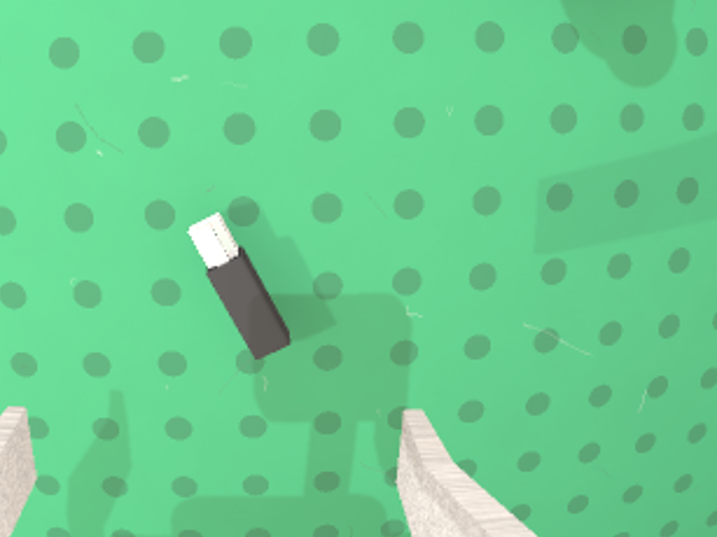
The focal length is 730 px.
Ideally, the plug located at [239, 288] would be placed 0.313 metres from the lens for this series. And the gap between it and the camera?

Roughly 0.249 metres

